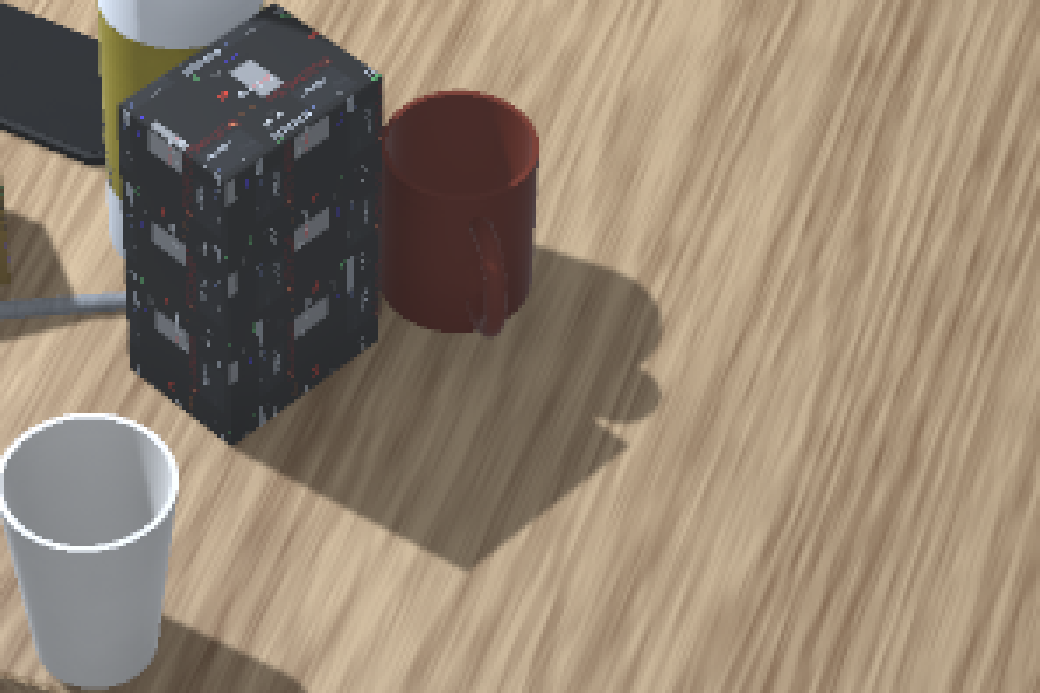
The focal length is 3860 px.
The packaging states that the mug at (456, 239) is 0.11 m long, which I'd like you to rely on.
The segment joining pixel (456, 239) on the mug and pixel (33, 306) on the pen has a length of 0.2 m.
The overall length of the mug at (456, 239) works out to 0.11 m.
